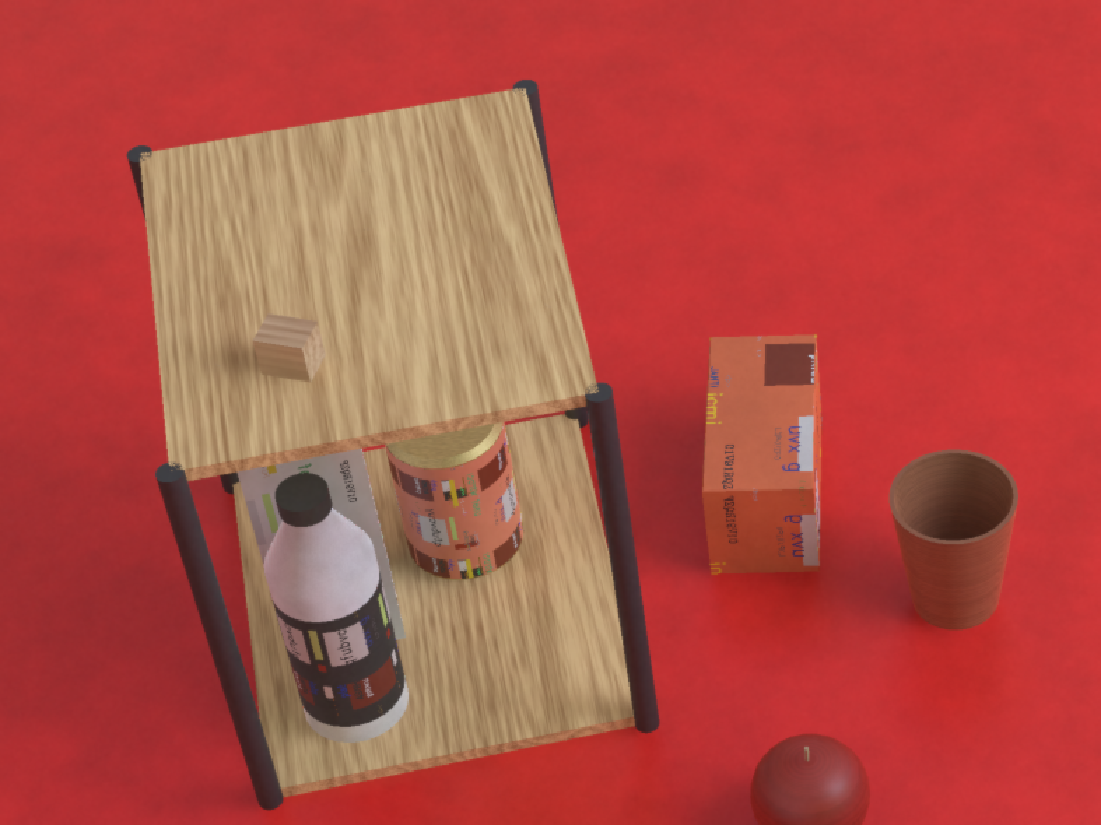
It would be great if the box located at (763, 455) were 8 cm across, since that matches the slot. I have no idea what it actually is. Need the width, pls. 7 cm.
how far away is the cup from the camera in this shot 181 cm.
